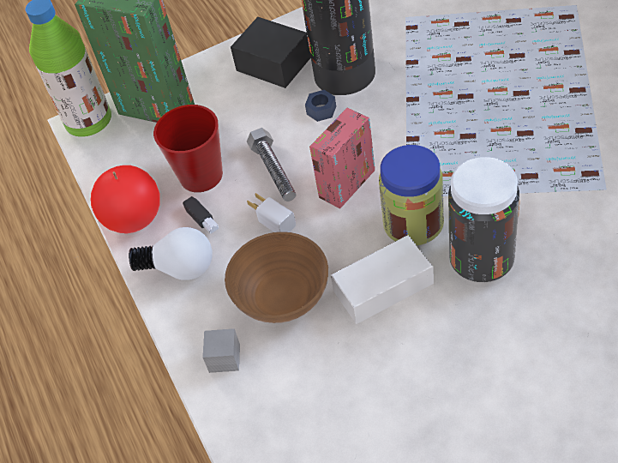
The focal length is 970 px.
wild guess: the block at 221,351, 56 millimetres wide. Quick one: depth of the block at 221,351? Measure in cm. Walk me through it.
Real span ~ 3.7 cm
Endpoints: (203, 352), (239, 349)
Span in the image = sqrt((239 - 203)**2 + (352 - 349)**2) = 36 px
Distance from the camera = focal length * real span / span in the image = 970 * 3.7 / 36 = 99.7 cm
